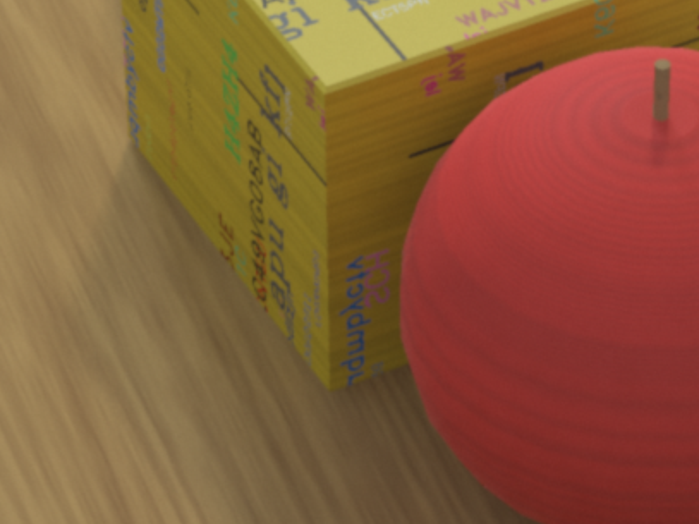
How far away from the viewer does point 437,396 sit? 0.792 m
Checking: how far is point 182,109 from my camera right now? 0.864 m
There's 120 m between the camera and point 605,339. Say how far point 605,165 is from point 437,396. 0.047 m
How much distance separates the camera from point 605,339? That 120 m doesn't fit this picture. I'd estimate 0.767 m.
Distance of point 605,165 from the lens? 0.774 m
